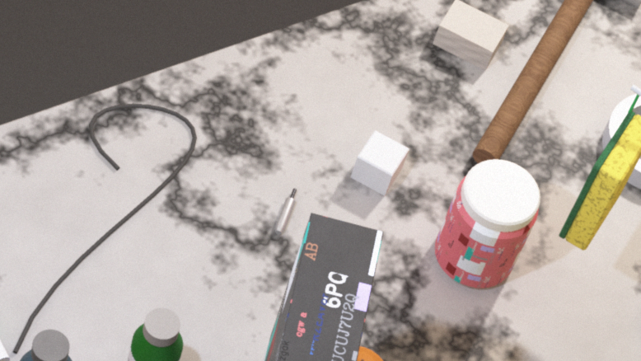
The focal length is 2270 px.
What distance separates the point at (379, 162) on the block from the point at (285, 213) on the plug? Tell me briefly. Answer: Around 0.1 metres.
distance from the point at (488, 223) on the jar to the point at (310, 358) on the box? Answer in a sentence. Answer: That's roughly 0.39 metres.
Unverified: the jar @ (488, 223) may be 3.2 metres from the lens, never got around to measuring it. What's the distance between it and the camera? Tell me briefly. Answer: 2 metres.
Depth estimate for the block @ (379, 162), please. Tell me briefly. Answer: Somewhere near 2.1 metres.
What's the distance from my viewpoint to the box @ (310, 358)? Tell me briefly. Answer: Somewhere near 1.66 metres.
